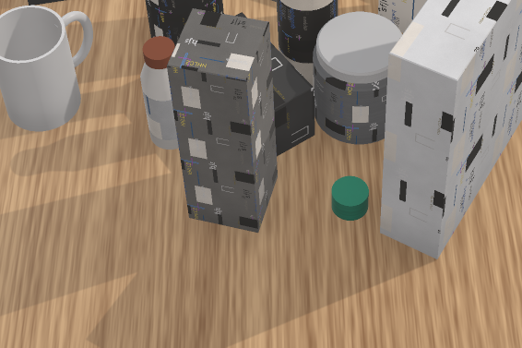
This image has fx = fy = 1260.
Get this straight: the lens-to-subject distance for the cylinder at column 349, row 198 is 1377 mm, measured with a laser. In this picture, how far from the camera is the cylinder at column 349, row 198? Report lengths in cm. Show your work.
Distance ≈ 137.7 cm (your figure)
So the depth is 137.7 cm.
